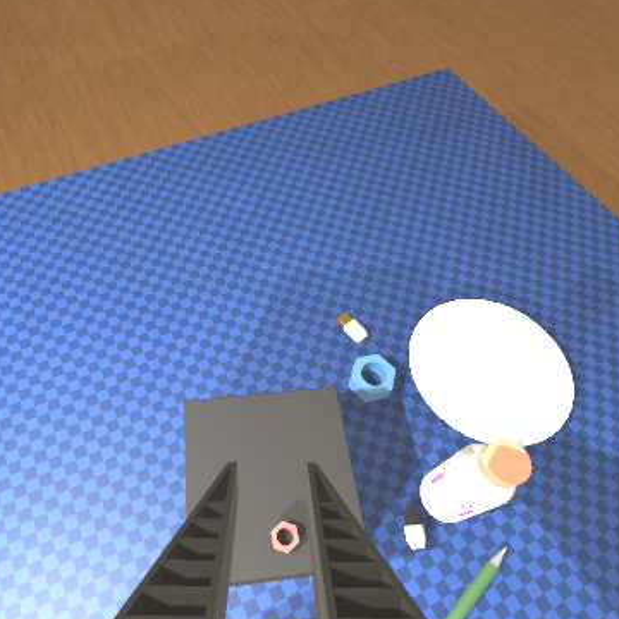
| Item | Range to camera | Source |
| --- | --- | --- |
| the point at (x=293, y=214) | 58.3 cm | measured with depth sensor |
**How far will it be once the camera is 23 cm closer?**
35.3 cm

